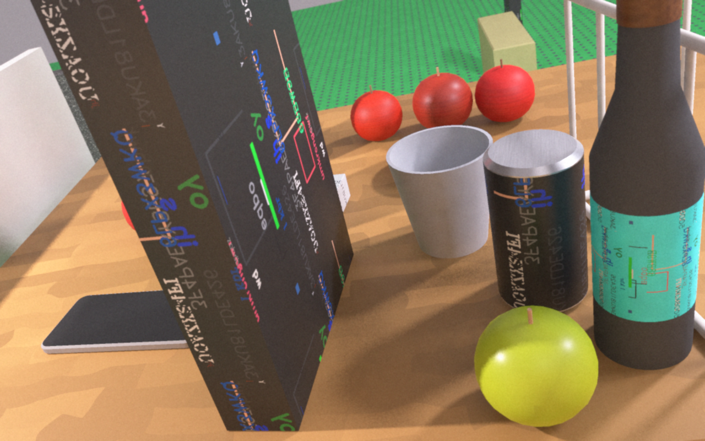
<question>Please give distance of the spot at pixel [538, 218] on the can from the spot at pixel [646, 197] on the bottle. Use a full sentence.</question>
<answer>From the spot at pixel [538, 218] on the can to the spot at pixel [646, 197] on the bottle it is 87mm.</answer>
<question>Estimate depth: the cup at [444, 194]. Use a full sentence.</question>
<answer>The z-distance from the camera to the cup at [444, 194] is 503mm.</answer>
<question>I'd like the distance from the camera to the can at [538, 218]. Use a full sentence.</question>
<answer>The distance between the lens and the can at [538, 218] is 415mm.</answer>
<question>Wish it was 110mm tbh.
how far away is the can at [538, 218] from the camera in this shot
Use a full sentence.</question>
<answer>Seen from the camera, the can at [538, 218] lies at a depth of 415mm.</answer>
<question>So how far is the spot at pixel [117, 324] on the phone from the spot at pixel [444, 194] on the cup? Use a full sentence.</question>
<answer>Going straight from the spot at pixel [117, 324] on the phone to the spot at pixel [444, 194] on the cup covers 307mm.</answer>
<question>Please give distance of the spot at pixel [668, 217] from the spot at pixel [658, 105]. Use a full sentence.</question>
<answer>The direct distance between the spot at pixel [668, 217] and the spot at pixel [658, 105] works out to 62mm.</answer>
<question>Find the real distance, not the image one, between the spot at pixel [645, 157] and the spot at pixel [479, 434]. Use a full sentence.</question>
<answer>Taking depth into account, the spot at pixel [645, 157] and the spot at pixel [479, 434] are 188mm apart.</answer>
